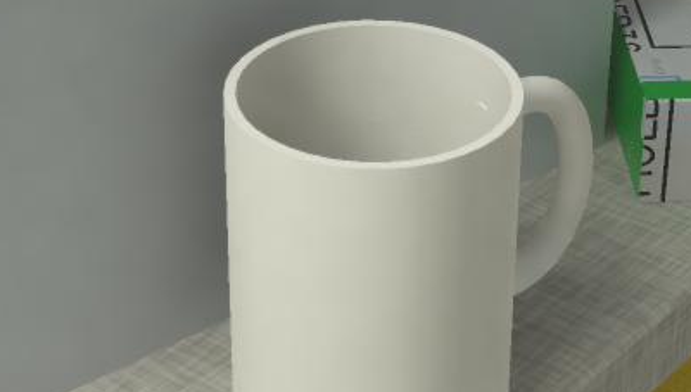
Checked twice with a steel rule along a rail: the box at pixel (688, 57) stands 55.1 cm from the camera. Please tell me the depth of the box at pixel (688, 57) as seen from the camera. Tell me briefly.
That's 55.1 cm.
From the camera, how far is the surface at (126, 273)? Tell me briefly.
The camera is 47.7 cm from the surface at (126, 273).
